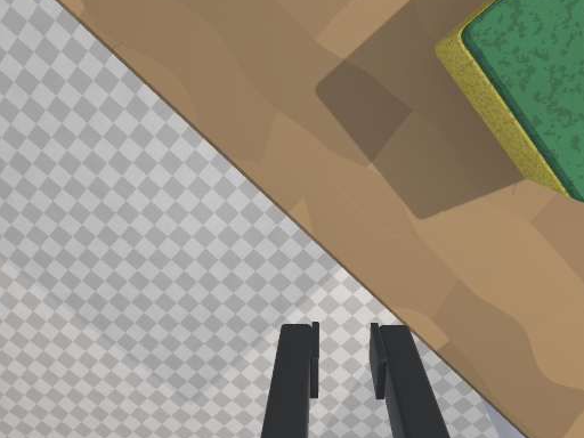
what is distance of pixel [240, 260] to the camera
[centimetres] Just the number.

98.3

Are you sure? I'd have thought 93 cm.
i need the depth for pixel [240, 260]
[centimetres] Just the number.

98.3

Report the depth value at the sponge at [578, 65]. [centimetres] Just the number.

9.8

